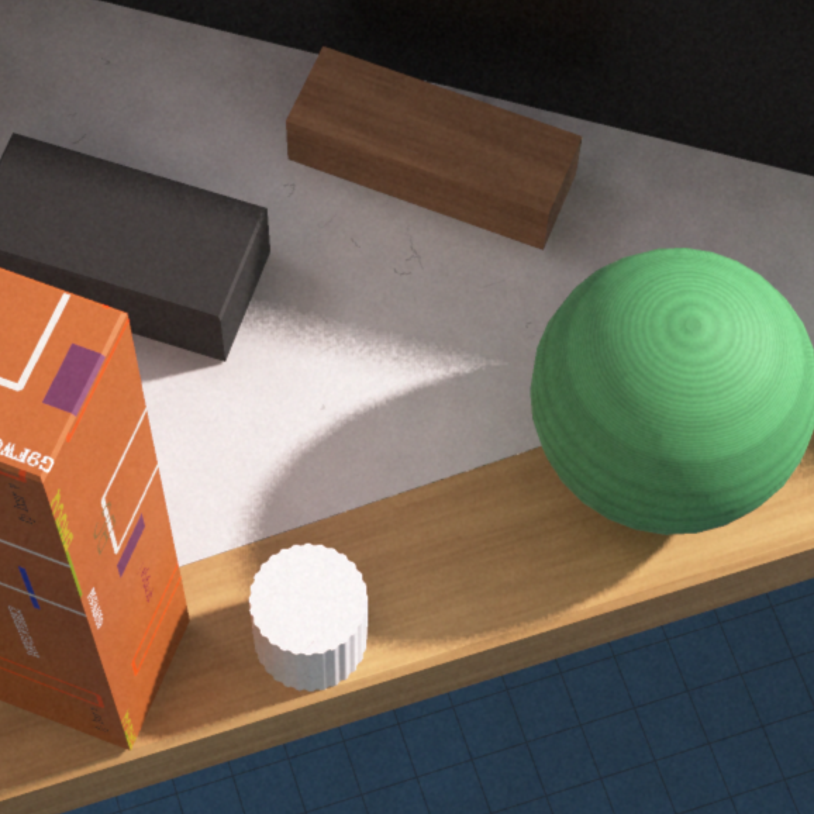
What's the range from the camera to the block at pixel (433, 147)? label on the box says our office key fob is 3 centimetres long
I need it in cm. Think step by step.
Actual span ≈ 7.7 cm
Edge pixels: (298, 99), (566, 194)
Span in pixels = √((566 - 298)² + (194 - 99)²) = 284 px
Focal length ≈ 2210 px
Distance = focal length × actual span / span in pixels = 2210 × 7.7 / 284 = 59.9 cm
